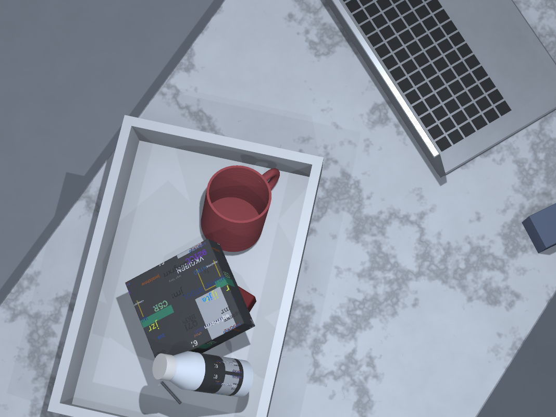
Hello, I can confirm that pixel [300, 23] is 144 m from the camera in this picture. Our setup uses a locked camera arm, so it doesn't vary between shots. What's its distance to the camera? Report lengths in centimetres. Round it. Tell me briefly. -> I think there's been a mix-up: it looks like 144 cm, not 144 m.
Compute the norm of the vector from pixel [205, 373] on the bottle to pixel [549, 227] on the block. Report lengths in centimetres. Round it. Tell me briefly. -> 48 cm or so.
